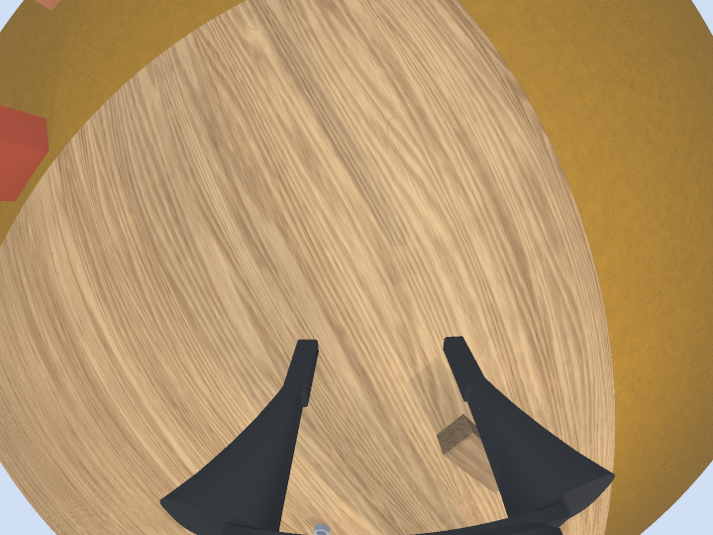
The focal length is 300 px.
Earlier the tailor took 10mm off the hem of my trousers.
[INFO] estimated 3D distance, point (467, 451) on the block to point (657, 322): 1897mm.
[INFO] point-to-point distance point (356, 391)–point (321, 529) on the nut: 148mm.
